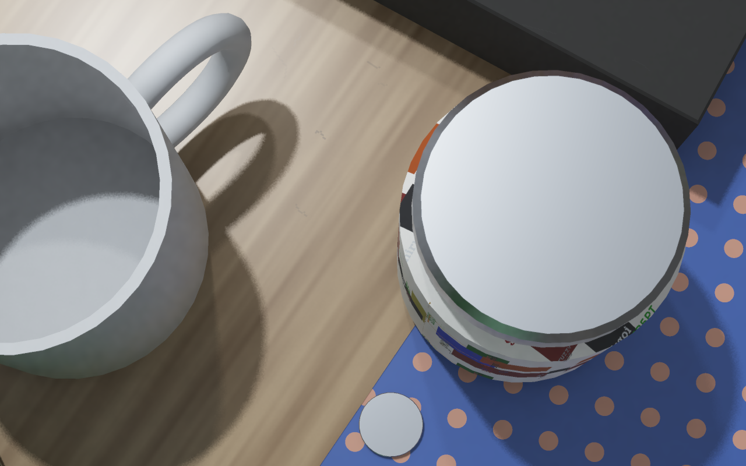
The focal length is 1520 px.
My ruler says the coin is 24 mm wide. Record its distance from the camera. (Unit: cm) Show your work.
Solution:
Physical size ≈ 2.4 cm (from the question)
Edges: (359, 424), (422, 424)
Size in pixels = 422 - 359 = 63 px
Depth = focal length × physical size / size in pixels = 1520 × 2.4 / 63 = 57.9 cm
